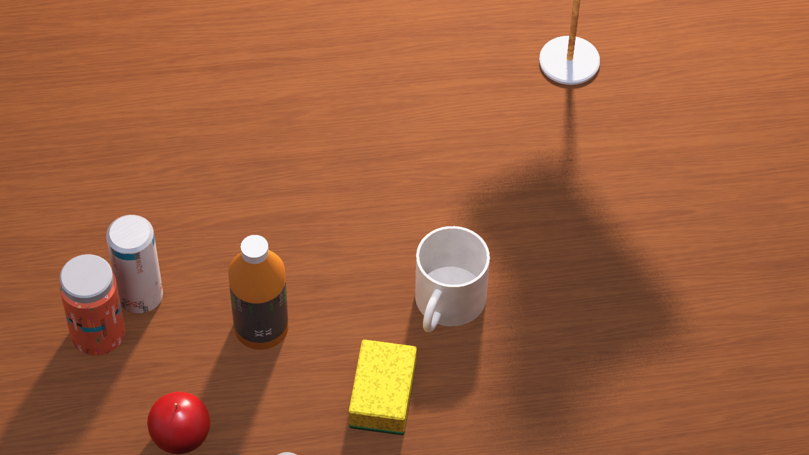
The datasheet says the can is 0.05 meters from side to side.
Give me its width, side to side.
0.05 meters
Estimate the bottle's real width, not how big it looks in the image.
~0.06 meters
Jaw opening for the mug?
~0.08 meters
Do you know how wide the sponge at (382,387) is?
~0.06 meters
